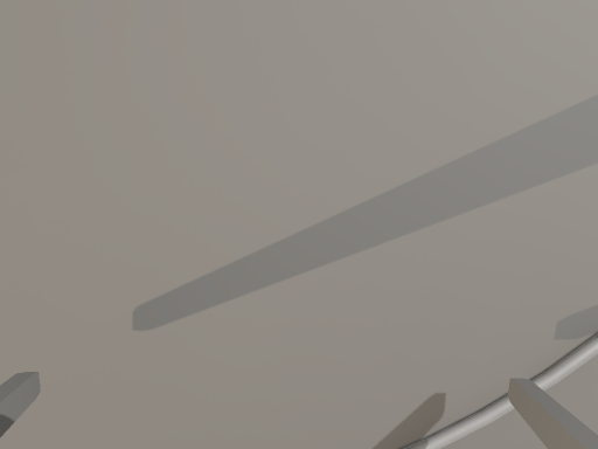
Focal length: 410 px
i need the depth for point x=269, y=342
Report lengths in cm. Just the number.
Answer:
10.6
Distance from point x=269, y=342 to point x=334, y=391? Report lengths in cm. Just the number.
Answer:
2.3
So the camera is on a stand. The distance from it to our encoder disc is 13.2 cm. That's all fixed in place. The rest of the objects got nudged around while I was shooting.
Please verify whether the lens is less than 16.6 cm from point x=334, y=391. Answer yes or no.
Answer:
yes
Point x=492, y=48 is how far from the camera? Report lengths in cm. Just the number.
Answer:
9.6
